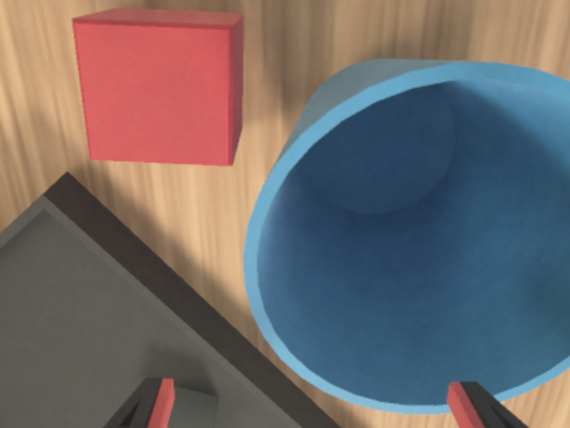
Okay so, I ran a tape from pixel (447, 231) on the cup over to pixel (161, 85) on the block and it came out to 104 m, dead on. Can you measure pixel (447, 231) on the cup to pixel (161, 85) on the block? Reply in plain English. About 104 mm, going by the photo. Is 104 m a typo?
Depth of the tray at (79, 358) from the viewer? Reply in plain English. I'd estimate 229 mm.
